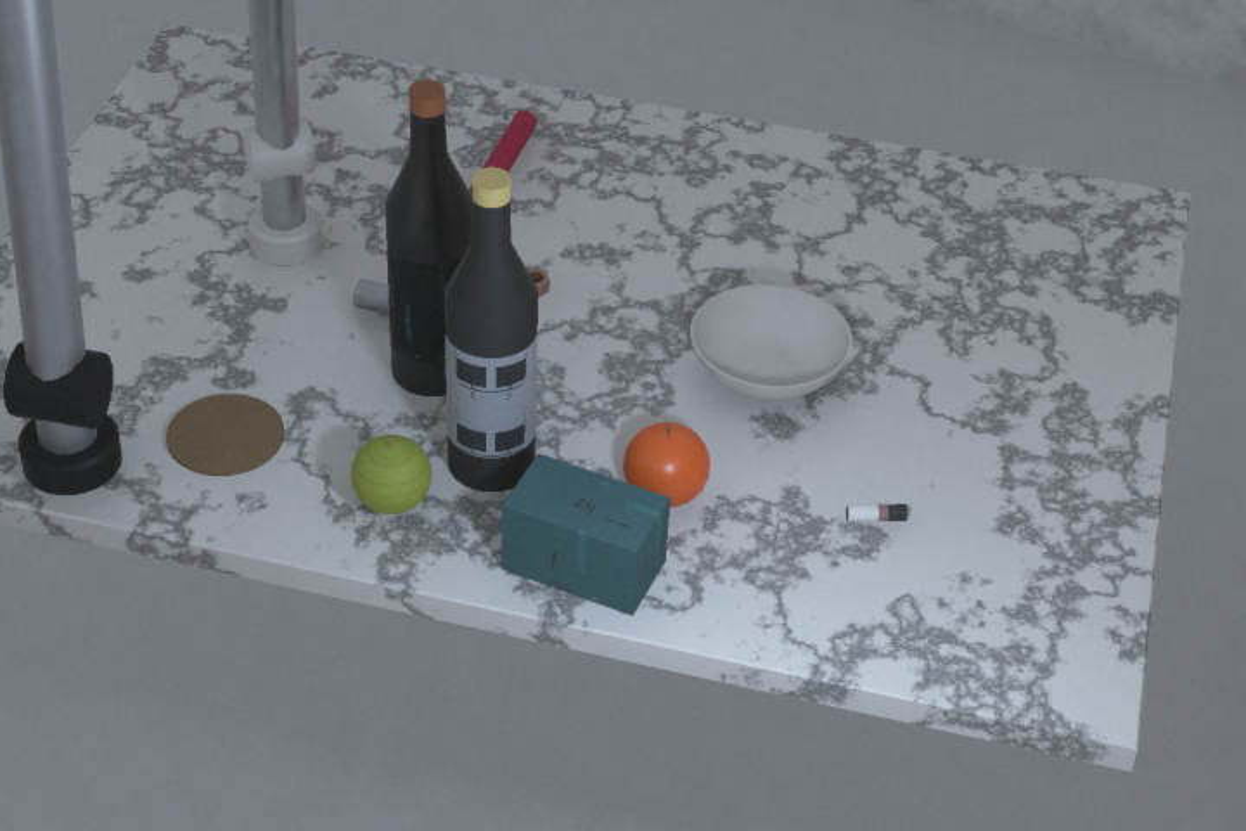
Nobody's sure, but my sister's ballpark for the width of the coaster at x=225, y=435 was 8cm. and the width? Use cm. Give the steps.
Depth ≈ 191.0 cm
Edge pixels: (166, 434), (282, 434)
Size in the image = 282 - 166 = 116 px
Focal length ≈ 2180 px
Actual size = depth × size in the image / focal length = 191.0 × 116 / 2180 = 10.2 cm
